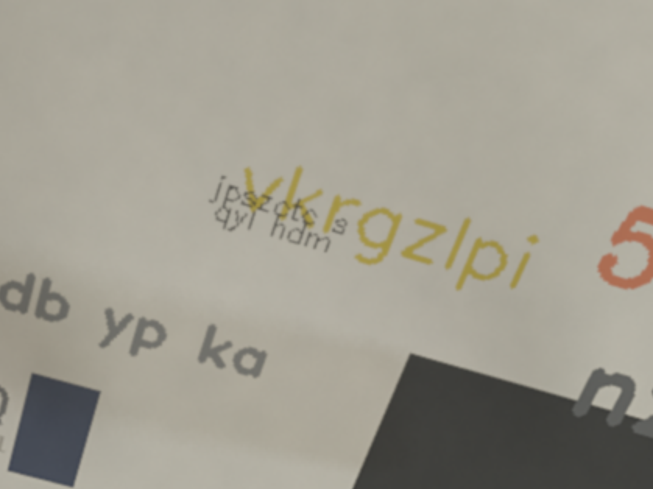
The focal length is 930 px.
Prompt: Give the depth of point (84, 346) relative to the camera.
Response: 137 millimeters

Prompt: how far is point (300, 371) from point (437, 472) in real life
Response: 28 millimeters

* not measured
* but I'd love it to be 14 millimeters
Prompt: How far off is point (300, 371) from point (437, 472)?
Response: 28 millimeters

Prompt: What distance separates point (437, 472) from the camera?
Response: 148 millimeters

